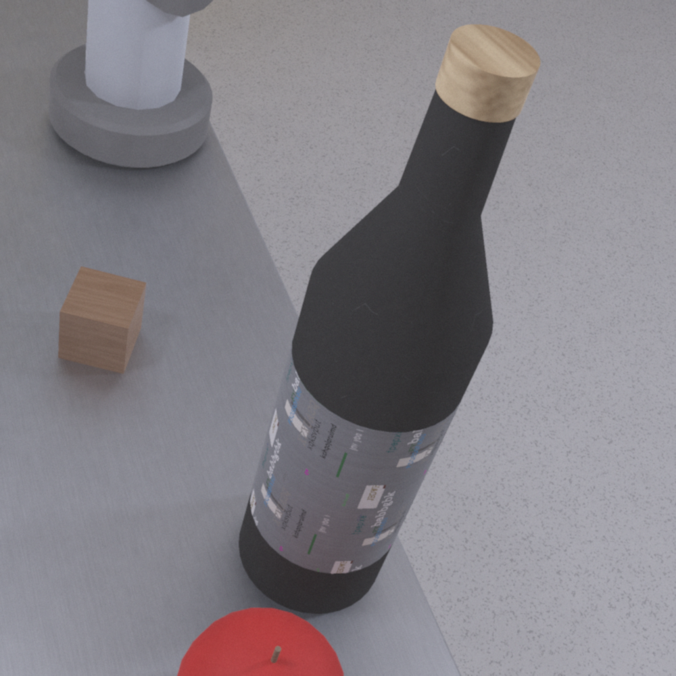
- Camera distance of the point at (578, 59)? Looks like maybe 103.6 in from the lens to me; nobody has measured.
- It's about 92.2 in away.
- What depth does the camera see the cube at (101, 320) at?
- About 22.3 in from the camera.
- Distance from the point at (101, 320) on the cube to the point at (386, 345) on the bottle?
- Somewhere around 9.4 in.
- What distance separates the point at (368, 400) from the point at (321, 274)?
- It's about 2.1 in.
